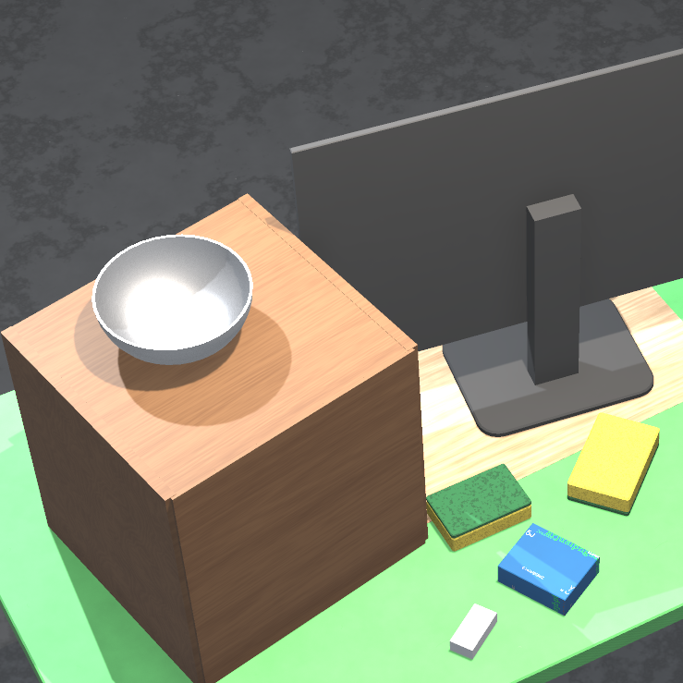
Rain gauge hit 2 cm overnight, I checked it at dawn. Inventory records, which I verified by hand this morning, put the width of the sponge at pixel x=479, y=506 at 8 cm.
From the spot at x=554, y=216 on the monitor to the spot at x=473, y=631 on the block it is 52 cm.
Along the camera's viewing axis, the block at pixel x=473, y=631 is 296 cm out.
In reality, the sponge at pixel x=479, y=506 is 8 cm wide.
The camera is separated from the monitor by 302 cm.
